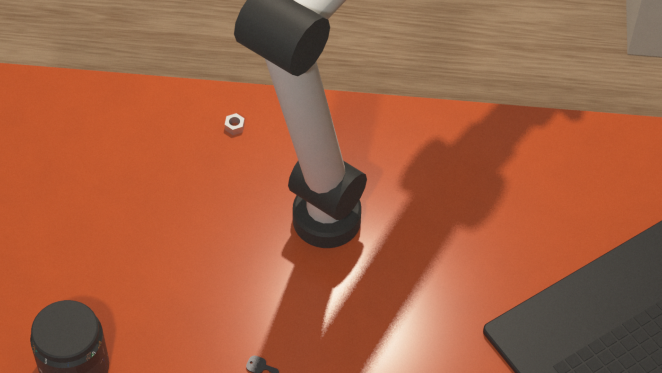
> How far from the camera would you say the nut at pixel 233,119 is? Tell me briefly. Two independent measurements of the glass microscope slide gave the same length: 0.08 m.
Roughly 2.18 m.
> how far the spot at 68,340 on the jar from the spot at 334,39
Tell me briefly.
1.51 m
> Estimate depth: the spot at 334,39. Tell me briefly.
Looks like 3.25 m.
